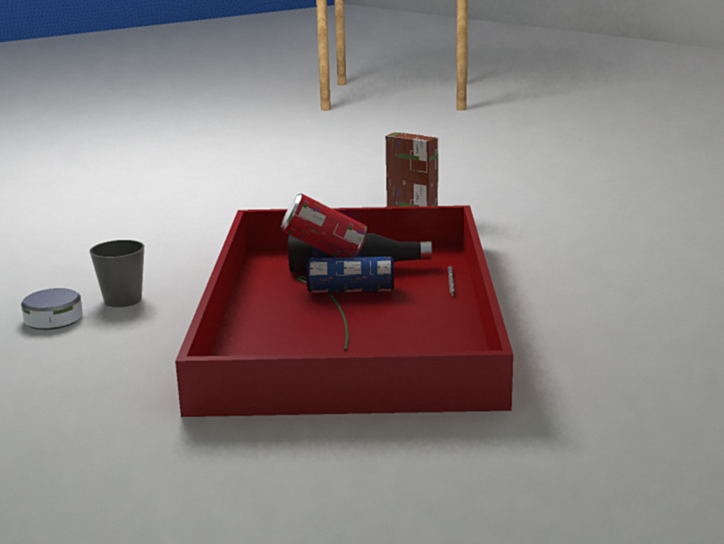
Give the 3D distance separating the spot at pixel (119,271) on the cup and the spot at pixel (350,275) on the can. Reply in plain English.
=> Roughly 0.35 meters.
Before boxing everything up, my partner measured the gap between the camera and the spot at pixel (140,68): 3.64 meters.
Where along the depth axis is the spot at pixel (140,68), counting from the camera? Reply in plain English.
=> The depth is 3.64 meters.
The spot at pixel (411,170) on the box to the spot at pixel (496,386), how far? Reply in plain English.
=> I get 0.74 meters.
